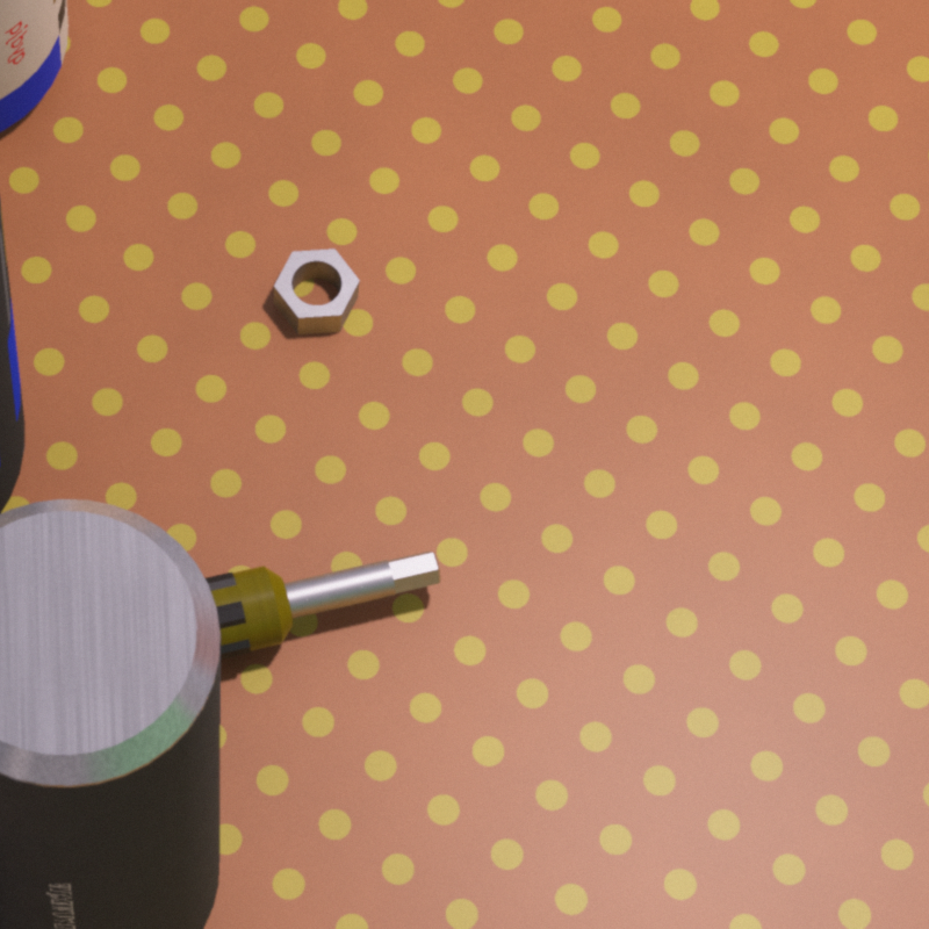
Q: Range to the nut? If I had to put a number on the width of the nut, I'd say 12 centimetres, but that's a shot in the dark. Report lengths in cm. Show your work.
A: Physical size ≈ 1.8 cm
Opposite edges: (274, 294), (358, 289)
Size in the image = √((358 − 274)² + (294 − 289)²) = 84 px
Focal length ≈ 3750 px
Distance from the camera = focal length × physical size ÷ size in the image = 3750 × 1.8 ÷ 84 = 80.4 cm
